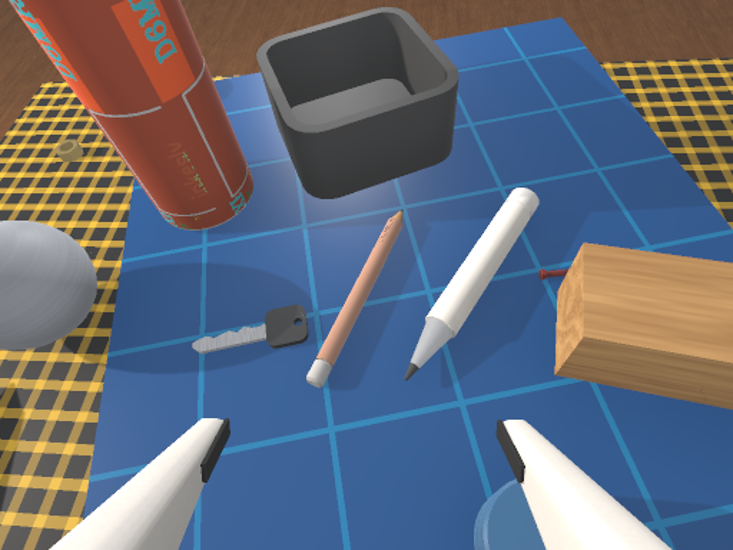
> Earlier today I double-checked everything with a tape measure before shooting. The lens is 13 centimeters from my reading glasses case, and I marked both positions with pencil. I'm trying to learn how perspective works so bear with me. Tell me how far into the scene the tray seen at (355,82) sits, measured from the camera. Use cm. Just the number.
29.1
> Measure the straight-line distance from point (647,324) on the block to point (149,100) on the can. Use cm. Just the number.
19.9
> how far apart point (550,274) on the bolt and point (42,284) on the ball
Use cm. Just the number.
21.4
